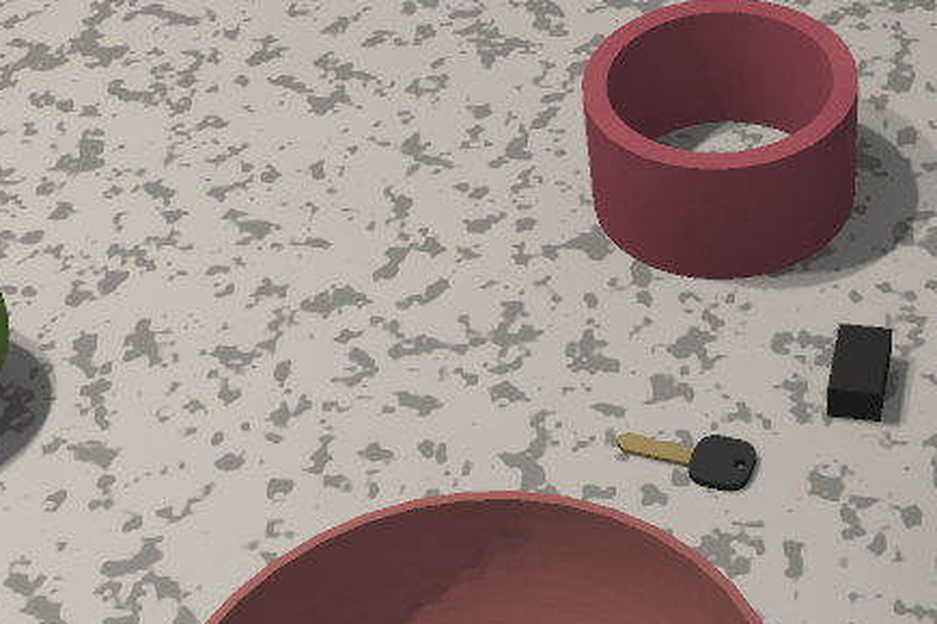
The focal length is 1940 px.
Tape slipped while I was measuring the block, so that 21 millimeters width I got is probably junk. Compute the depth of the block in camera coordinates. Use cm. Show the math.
Real span ≈ 1.7 cm
Opposite edges: (833, 368), (886, 376)
Apparent span = √((886 - 833)² + (376 - 368)²) = 54 px
Depth = focal length × real span / apparent span = 1940 × 1.7 / 54 = 61.1 cm
